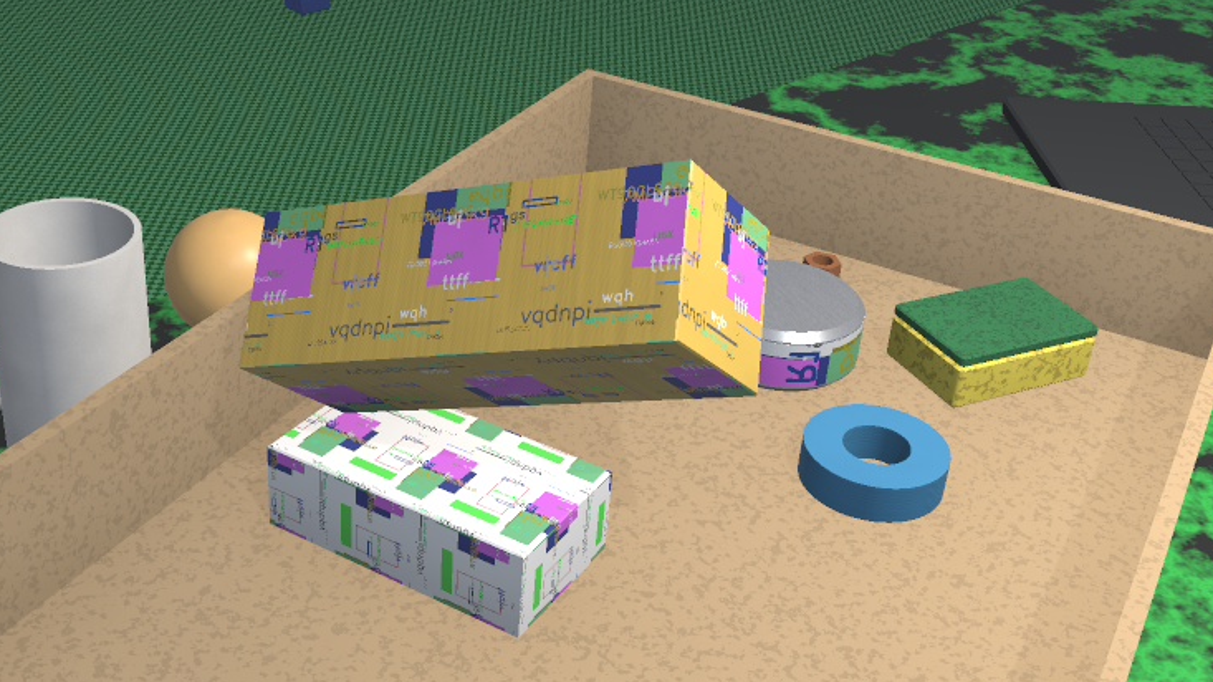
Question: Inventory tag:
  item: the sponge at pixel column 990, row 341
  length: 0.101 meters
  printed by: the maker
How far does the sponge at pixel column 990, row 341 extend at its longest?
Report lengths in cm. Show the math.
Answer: Physical size ≈ 10.1 cm, as given
So the length is 10.1 cm.
